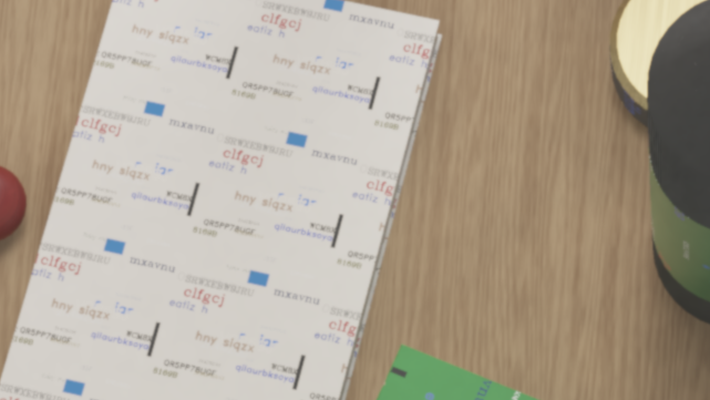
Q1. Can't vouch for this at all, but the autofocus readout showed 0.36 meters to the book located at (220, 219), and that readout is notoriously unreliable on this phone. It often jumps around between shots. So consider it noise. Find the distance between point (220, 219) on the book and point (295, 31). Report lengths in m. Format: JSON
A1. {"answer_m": 0.11}

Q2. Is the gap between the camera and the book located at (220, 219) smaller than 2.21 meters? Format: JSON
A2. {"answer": true}

